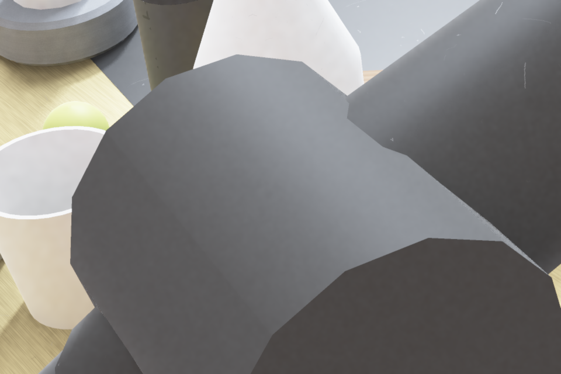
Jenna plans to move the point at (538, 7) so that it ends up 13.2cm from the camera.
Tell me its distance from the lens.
The point at (538, 7) is at a depth of 46.2cm.
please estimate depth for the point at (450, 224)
The range from the camera to the point at (450, 224) is 39.3cm.
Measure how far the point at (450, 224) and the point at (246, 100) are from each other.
Taking depth into account, the point at (450, 224) and the point at (246, 100) are 7.9cm apart.
